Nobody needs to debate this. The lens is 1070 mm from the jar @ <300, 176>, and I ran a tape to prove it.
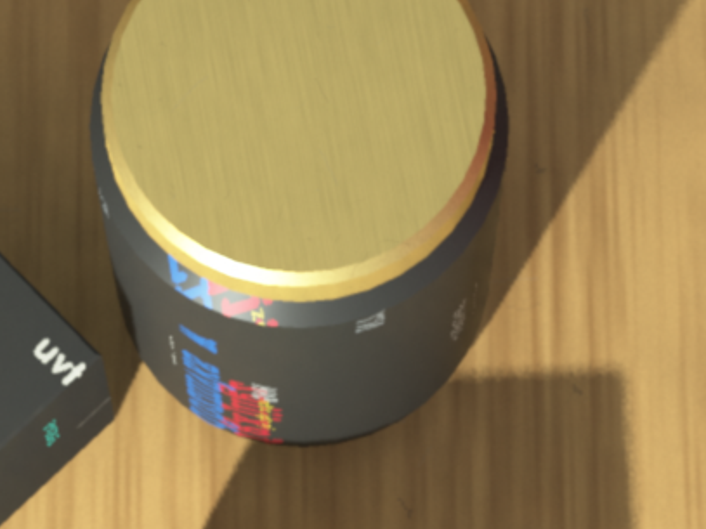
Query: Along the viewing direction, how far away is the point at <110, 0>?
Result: 1263 mm.
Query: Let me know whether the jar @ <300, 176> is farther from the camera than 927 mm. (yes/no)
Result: Yes.
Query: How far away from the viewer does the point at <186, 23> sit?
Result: 1081 mm.
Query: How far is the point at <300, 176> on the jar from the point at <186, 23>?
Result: 50 mm.
